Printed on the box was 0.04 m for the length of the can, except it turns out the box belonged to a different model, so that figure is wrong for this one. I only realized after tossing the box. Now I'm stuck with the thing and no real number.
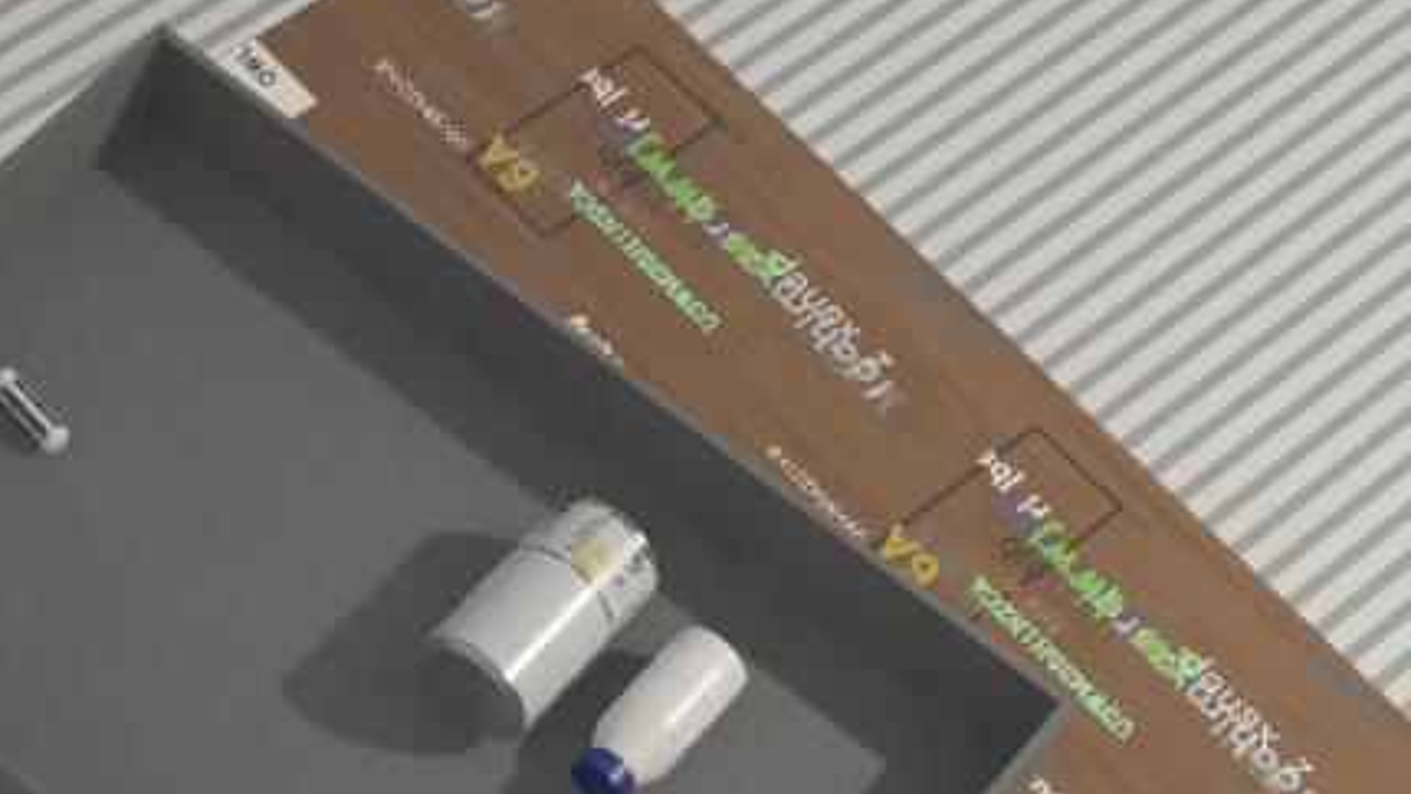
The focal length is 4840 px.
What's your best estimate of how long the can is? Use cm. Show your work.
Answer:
Depth ≈ 242.7 cm
Edge pixels: (447, 713), (632, 522)
Apparent size = √((632 − 447)² + (713 − 522)²) = 266 px
Actual size = depth × apparent size ÷ focal length = 242.7 × 266 ÷ 4840 = 13.3 cm
